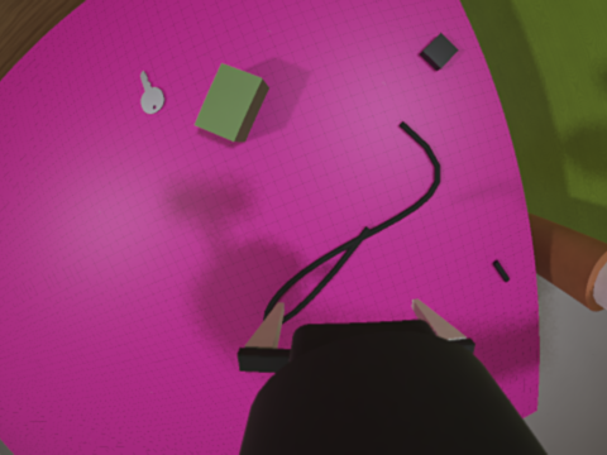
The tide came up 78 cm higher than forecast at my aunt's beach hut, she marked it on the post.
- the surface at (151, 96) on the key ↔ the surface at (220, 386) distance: 32 cm.
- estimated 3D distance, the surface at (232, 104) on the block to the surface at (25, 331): 46 cm.
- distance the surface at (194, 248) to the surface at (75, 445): 54 cm.
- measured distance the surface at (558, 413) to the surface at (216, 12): 242 cm.
